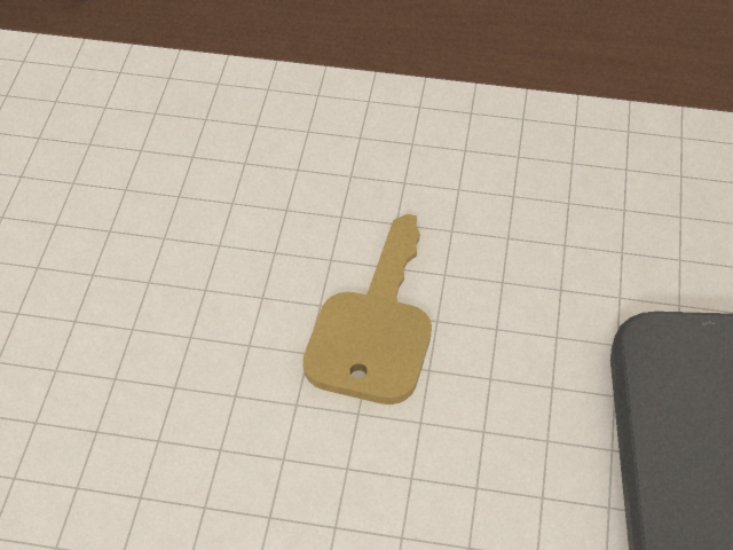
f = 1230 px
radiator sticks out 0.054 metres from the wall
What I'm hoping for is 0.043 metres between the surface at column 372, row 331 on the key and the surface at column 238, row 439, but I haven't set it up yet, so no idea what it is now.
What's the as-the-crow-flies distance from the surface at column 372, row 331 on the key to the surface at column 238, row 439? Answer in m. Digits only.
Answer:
0.04
